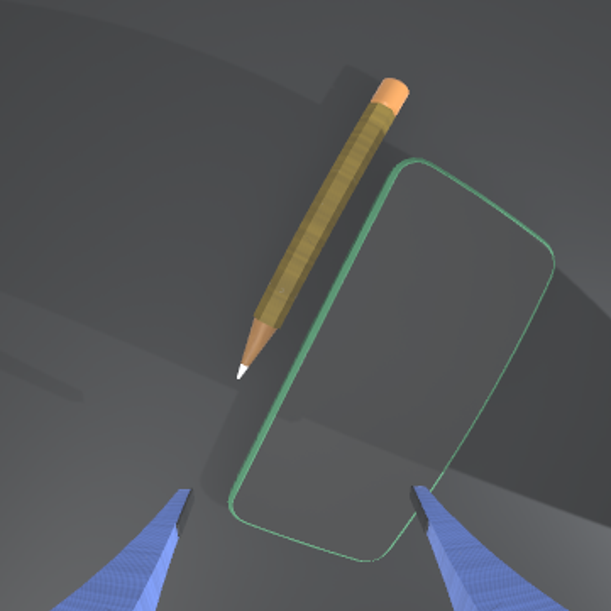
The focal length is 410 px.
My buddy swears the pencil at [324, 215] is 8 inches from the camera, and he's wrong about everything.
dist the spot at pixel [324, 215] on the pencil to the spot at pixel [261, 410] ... 3 inches
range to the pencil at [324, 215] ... 5 inches
